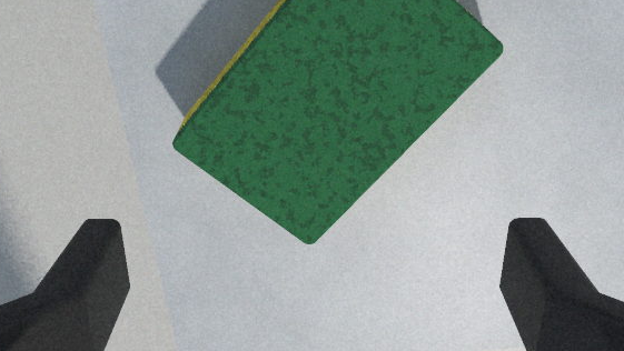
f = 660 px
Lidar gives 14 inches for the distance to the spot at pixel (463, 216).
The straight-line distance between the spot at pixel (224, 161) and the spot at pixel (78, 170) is 3.7 inches.
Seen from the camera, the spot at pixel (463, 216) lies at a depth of 14 inches.
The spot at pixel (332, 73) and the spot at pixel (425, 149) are 3.1 inches apart.
